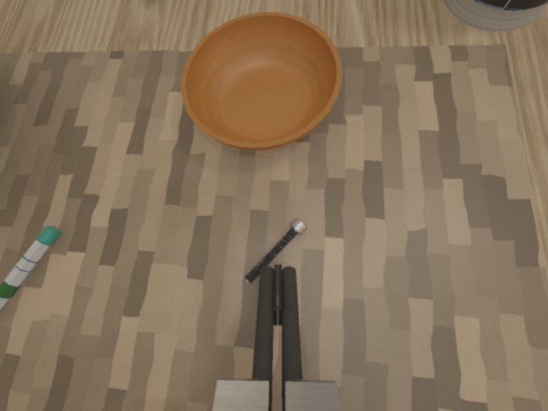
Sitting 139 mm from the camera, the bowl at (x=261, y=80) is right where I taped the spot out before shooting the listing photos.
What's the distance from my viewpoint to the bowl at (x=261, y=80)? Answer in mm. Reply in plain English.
139 mm.
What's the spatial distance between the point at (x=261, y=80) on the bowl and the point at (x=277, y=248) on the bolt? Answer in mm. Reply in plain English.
I get 85 mm.
